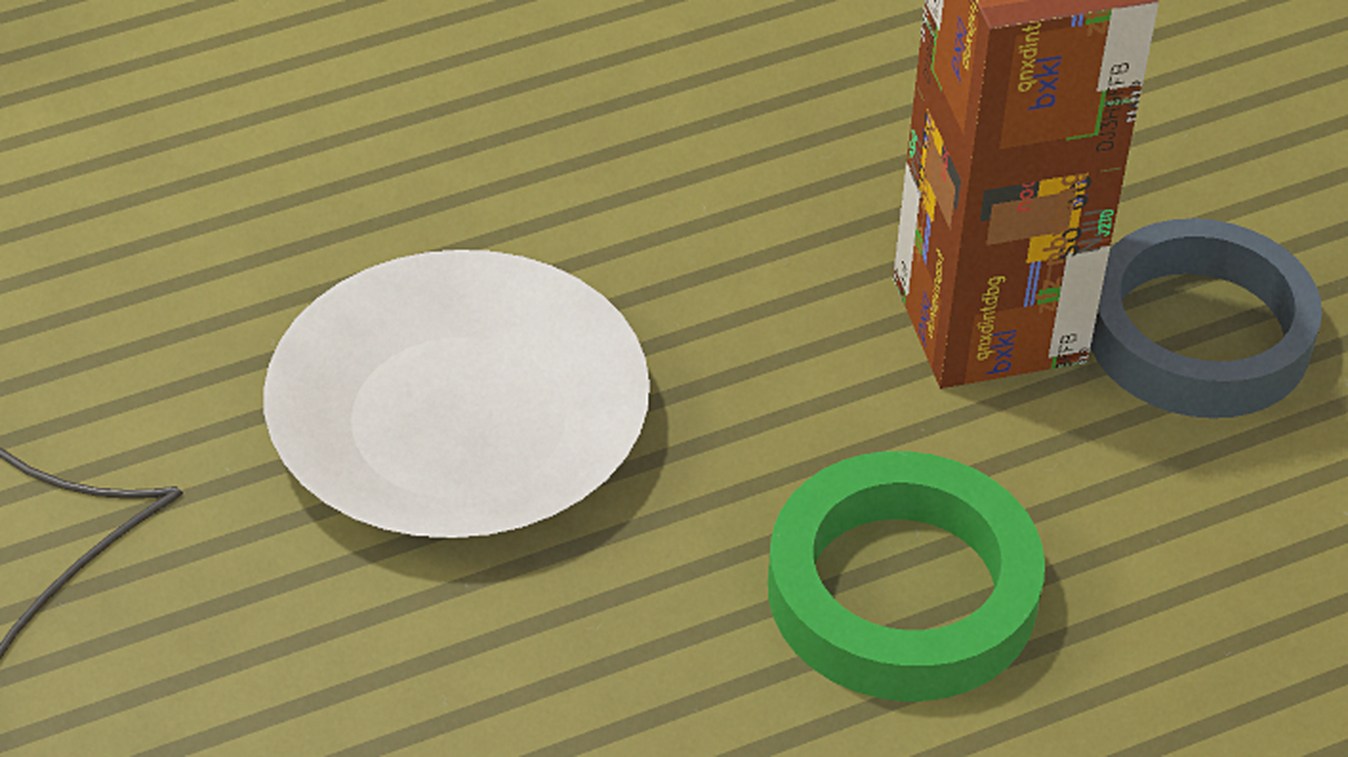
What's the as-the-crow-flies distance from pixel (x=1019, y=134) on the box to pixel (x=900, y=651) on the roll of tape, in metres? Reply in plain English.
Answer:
Around 0.21m, point to point.
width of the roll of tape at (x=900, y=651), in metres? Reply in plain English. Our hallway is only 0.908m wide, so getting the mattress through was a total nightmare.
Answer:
I'd estimate 0.11m.
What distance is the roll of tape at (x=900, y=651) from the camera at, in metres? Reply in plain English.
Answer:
Its depth is about 1.042m.
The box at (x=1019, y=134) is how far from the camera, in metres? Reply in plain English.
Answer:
About 1.054m.
